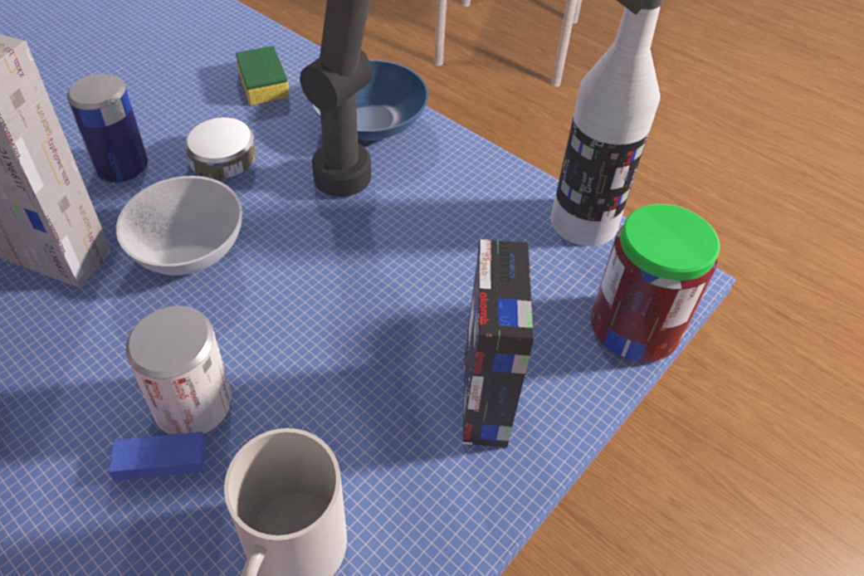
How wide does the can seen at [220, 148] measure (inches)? 3.2
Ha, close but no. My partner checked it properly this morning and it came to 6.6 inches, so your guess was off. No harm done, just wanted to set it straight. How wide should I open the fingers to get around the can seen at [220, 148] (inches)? 6.6
